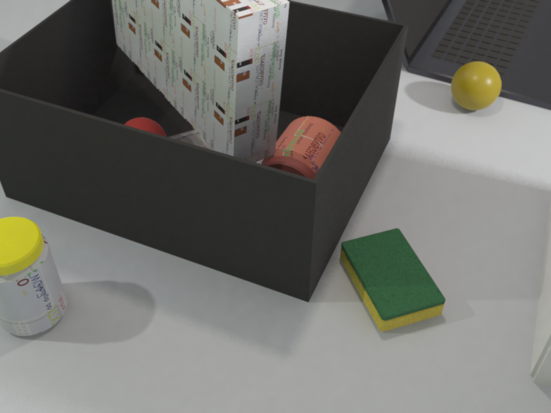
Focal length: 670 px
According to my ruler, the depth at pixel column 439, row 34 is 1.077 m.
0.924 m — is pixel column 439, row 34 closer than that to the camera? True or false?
false
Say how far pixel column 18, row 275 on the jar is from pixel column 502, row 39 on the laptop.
0.814 m
